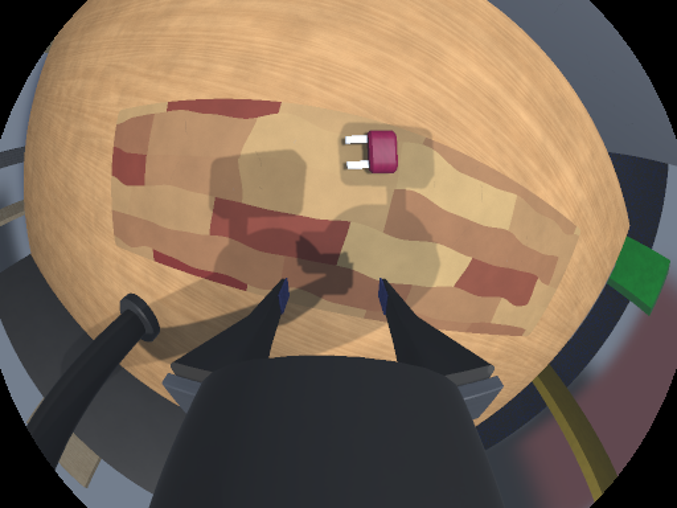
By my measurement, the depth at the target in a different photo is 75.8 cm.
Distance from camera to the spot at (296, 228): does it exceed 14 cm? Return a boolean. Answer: True
